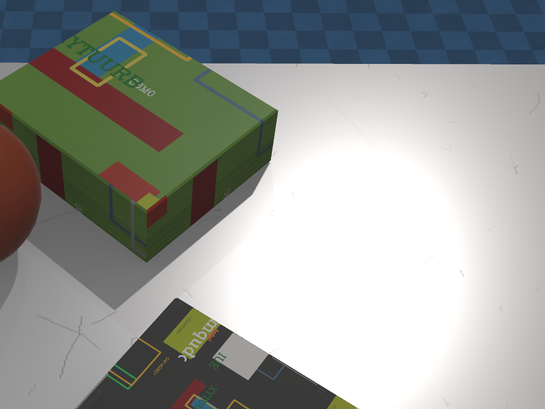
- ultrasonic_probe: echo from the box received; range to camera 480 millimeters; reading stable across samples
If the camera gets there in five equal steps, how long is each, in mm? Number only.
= 96
